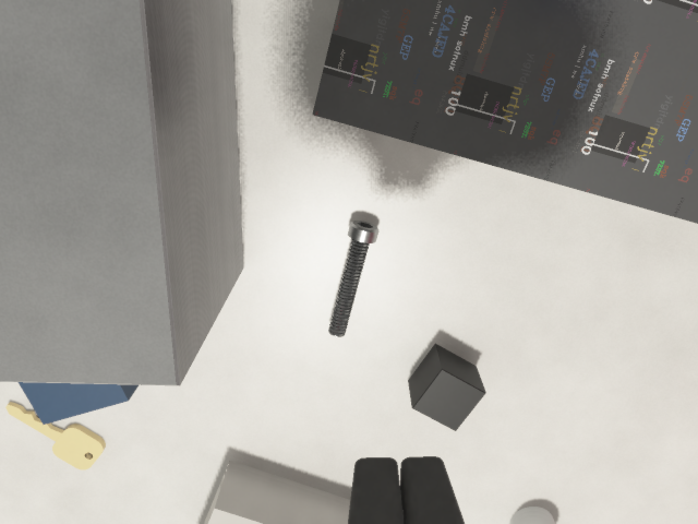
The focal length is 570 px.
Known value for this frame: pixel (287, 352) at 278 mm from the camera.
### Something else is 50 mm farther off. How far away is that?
328 mm

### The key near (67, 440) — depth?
294 mm

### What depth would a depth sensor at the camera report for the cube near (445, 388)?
255 mm

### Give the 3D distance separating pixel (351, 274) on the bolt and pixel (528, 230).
81 mm

